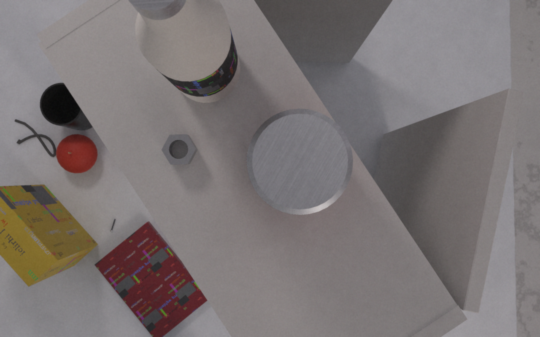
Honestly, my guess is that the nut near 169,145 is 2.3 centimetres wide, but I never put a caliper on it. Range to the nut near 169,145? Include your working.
True size ~ 3.0 cm
Edges: (161, 150), (197, 148)
Size in pixels = sqrt((197 - 161)**2 + (150 - 148)**2) = 36 px
Focal length ~ 570 px
Distance from the camera = focal length * true size / size in pixels = 570 * 3.0 / 36 = 47.5 cm
